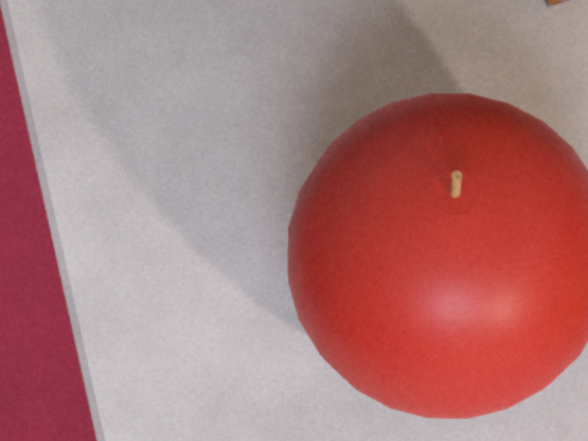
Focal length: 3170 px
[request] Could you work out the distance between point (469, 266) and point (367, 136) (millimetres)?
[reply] roughly 46 millimetres
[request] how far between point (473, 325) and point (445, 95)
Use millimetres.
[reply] roughly 64 millimetres
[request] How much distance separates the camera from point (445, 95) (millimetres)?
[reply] roughly 801 millimetres
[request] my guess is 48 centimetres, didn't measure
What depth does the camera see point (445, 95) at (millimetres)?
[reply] roughly 801 millimetres
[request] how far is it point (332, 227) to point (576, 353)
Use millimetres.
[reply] roughly 72 millimetres
